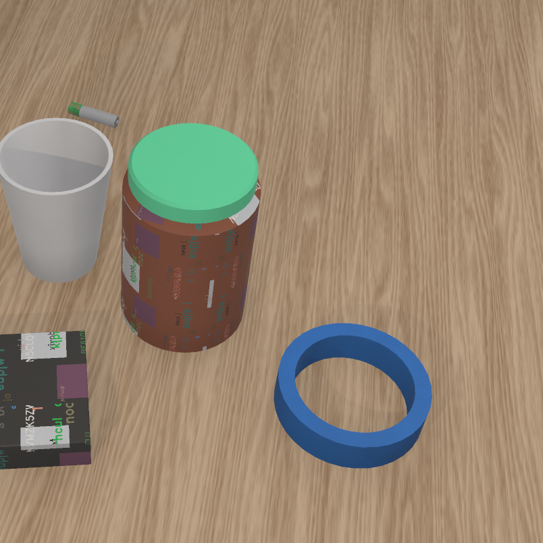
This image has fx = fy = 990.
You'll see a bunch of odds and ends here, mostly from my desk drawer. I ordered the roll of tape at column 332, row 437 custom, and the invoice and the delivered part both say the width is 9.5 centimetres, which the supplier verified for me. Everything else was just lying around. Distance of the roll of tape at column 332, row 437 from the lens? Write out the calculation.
Real span ≈ 9.5 cm (from the question)
Opposite edges: (279, 366), (423, 424)
Span in the image = √((423 - 279)² + (424 - 366)²) = 155 px
Distance = focal length · real span / span in the image = 990 · 9.5 / 155 = 60.7 cm
